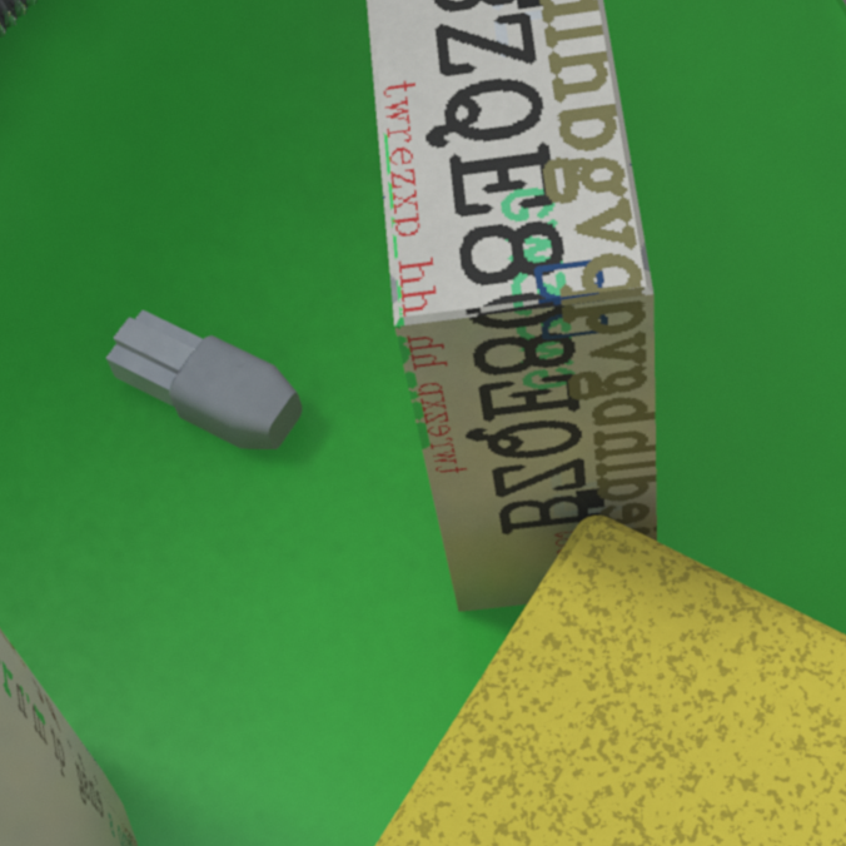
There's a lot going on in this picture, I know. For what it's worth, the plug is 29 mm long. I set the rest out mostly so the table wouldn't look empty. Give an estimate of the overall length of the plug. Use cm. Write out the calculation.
Real span ≈ 2.9 cm (as stated)
Answer: 2.9 cm
